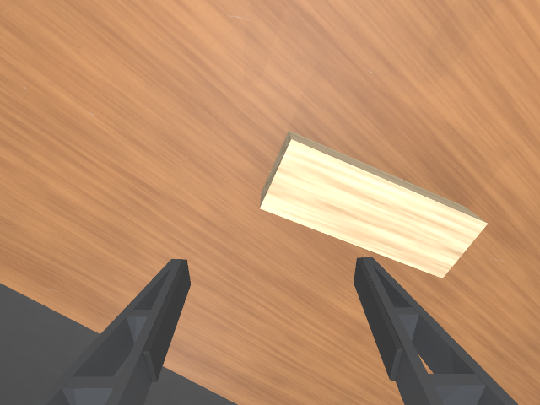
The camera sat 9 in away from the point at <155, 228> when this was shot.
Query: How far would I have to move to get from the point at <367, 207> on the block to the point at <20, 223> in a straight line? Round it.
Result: ~10 in.
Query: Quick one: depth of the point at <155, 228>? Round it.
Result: 9 in.
